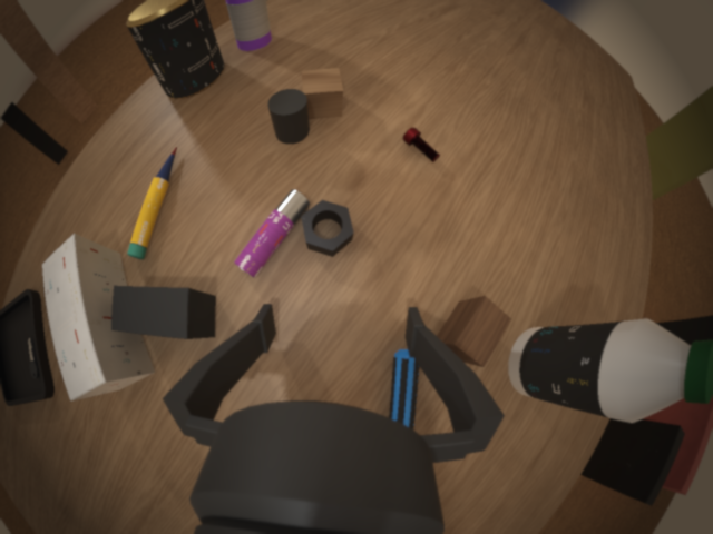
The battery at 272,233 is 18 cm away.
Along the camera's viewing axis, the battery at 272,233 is 18 cm out.
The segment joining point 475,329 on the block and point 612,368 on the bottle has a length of 9 cm.
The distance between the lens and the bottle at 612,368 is 9 cm.
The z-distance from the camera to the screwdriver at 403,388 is 17 cm.
